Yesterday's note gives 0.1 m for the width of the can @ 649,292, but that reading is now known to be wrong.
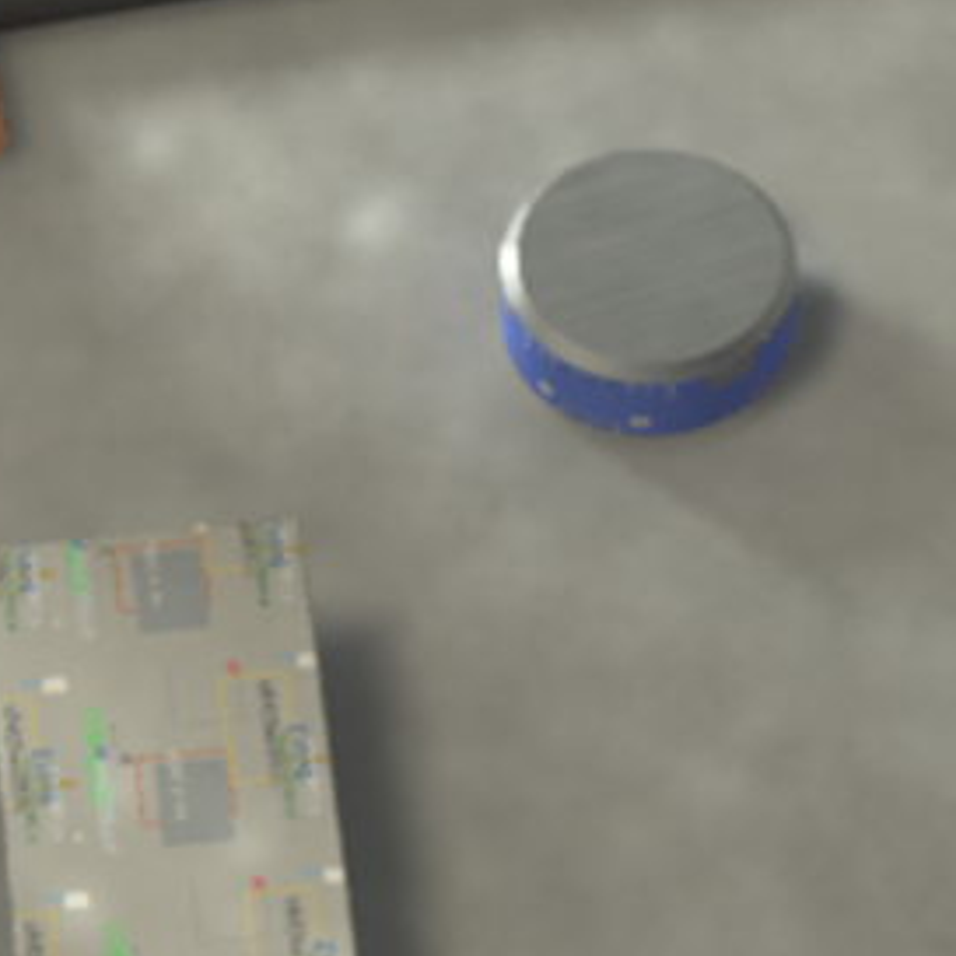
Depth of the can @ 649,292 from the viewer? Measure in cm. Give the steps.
Real size: about 8.3 cm
Endpoints: (502, 292), (793, 292)
Apparent size = 793 - 502 = 291 px
Focal length: about 6770 px
Depth = focal length * real size / apparent size = 6770 * 8.3 / 291 = 193.1 cm
